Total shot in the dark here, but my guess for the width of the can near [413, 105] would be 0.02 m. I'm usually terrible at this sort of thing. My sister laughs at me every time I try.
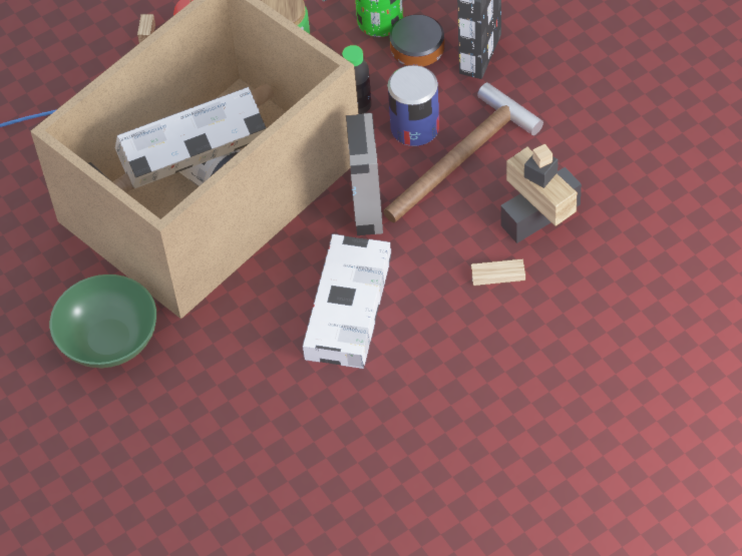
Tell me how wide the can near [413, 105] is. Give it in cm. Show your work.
Distance ≈ 309.1 cm
Edge pixels: (389, 106), (438, 104)
Size in pixels = √((438 - 389)² + (106 - 104)²) = 49 px
Focal length ≈ 2090 px
Physical size = distance × size in pixels / focal length = 309.1 × 49 / 2090 = 7.2 cm
